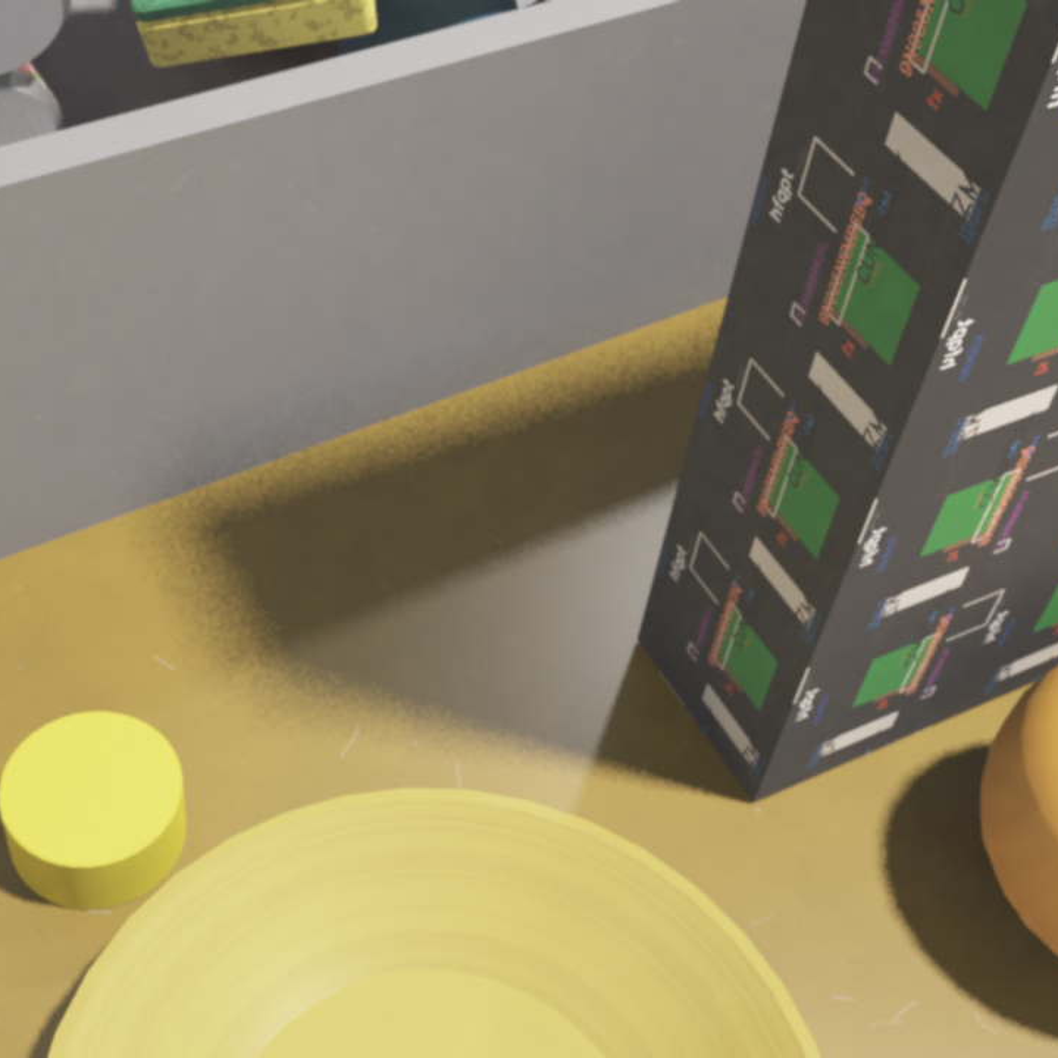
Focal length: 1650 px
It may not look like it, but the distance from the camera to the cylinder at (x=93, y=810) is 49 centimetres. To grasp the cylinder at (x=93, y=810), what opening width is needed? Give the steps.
Depth = 49.0 cm (your figure)
Opposite edges: (7, 832), (180, 788)
Size in pixels = √((180 - 7)² + (832 - 788)²) = 179 px
True size = depth × size in pixels / focal length = 49.0 × 179 / 1650 = 5.3 cm
